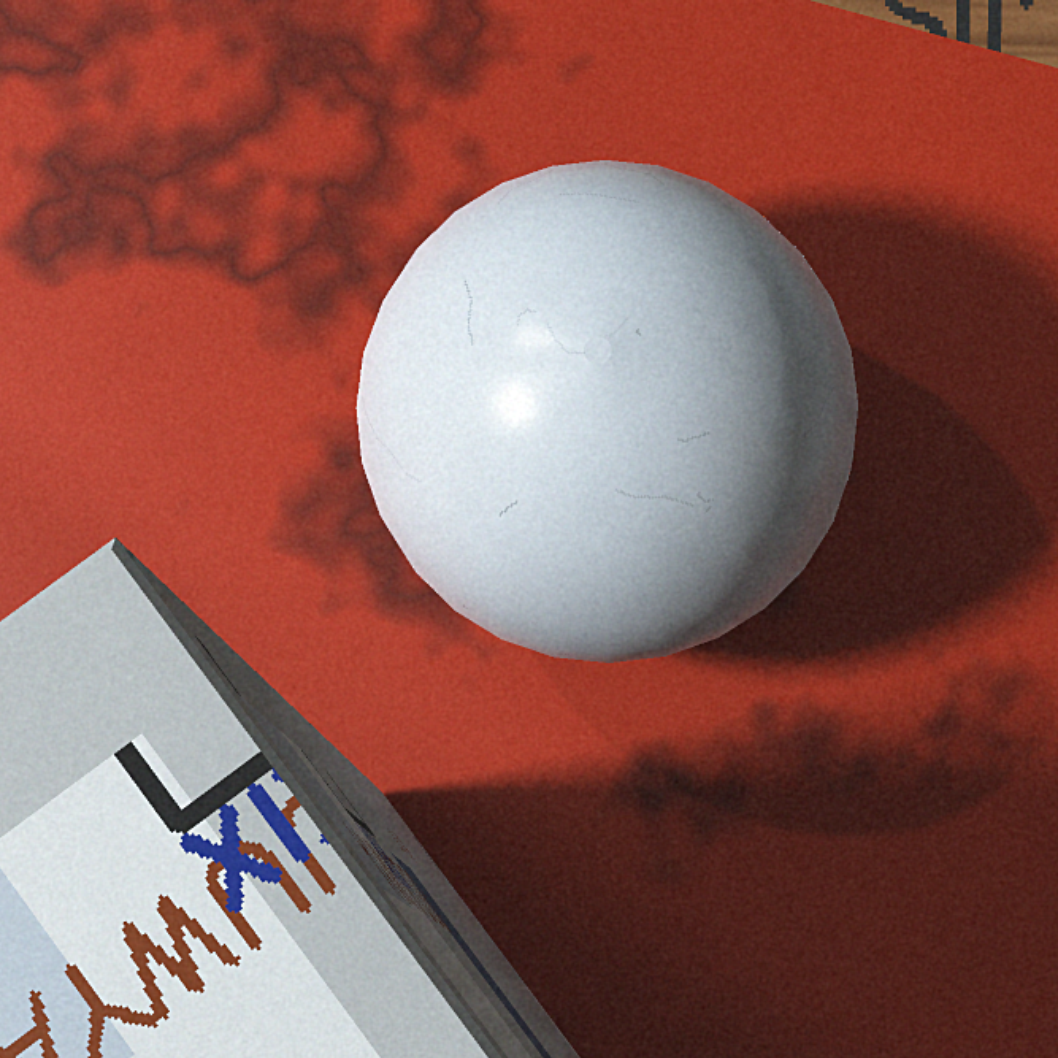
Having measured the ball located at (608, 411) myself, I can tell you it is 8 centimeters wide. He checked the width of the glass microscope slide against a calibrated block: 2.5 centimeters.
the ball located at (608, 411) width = 8 centimeters
